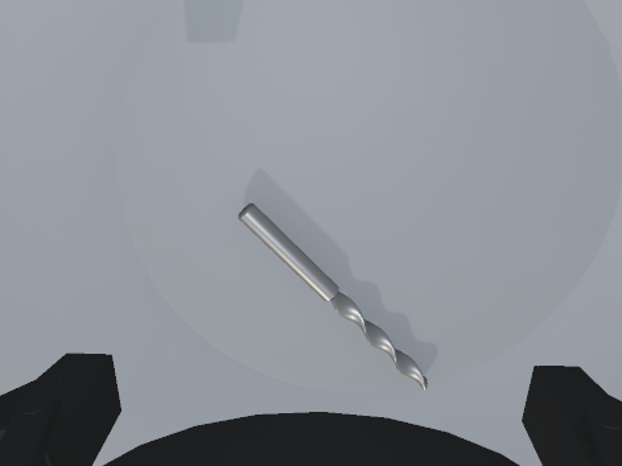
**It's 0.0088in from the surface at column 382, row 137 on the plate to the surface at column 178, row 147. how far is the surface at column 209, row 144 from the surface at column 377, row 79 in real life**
1.9in

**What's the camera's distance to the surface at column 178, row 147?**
5.4in

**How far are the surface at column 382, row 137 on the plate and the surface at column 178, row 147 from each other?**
It looks closer to 2.1in, so I'd double-check that 0.0088in.

